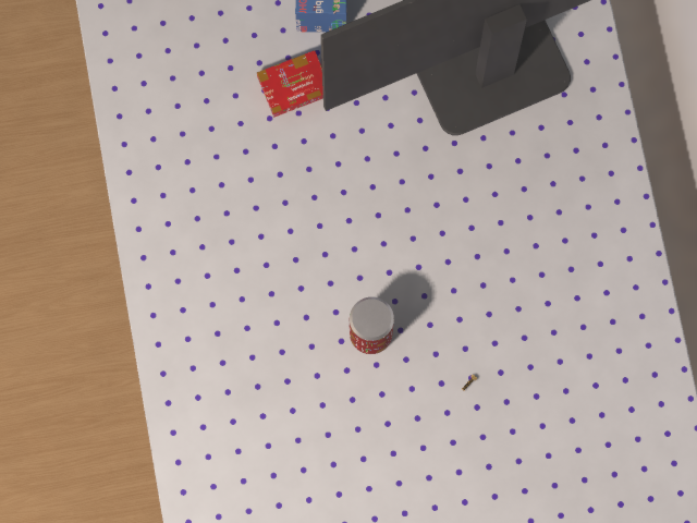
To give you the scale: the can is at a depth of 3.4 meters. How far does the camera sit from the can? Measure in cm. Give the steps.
Distance ~ 340.0 cm (from the question)
There's nothing to calculate: the depth is 340.0 cm.
